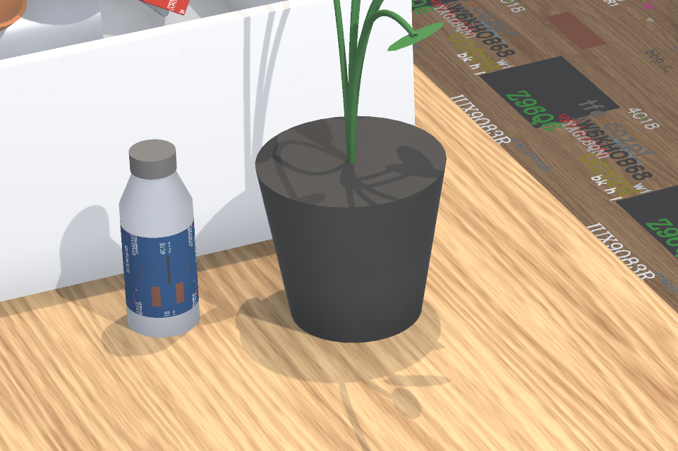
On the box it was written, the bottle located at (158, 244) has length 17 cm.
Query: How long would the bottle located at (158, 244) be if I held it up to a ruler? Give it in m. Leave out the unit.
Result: 0.17
